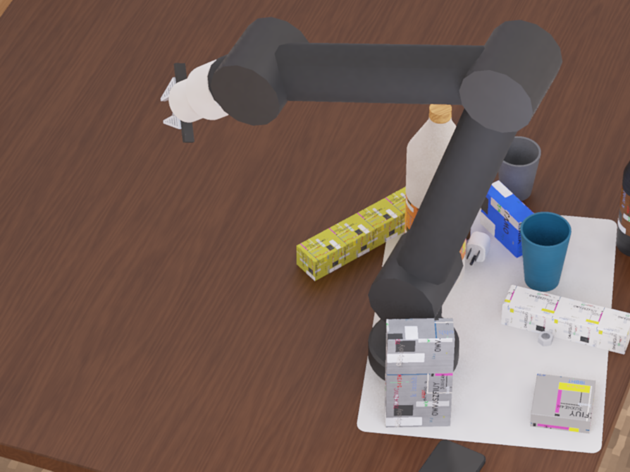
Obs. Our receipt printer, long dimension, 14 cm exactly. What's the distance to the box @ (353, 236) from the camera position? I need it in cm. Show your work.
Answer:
Actual span ≈ 17.8 cm
Endpoints: (300, 266), (405, 209)
Apparent span = sqrt((405 - 300)^2 + (266 - 209)^2) = 119 px
Focal length ≈ 2670 px
Distance from the camera = focal length * actual span / apparent span = 2670 * 17.8 / 119 = 399.4 cm
